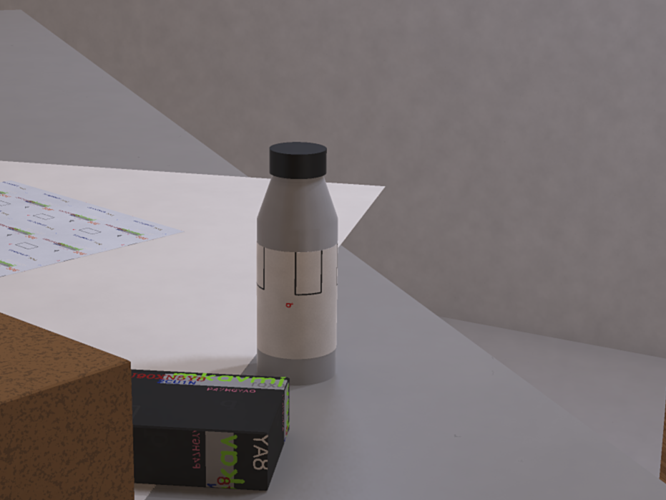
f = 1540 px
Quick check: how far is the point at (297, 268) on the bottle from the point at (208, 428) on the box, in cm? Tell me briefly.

Close to 13.8 cm.

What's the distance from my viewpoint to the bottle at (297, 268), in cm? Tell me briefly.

Approximately 80 cm.

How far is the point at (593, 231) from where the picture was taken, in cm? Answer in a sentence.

The point at (593, 231) sits about 346.9 cm away.

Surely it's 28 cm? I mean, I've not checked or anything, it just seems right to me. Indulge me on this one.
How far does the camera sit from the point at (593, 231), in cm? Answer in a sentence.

I'd estimate 346.9 cm.

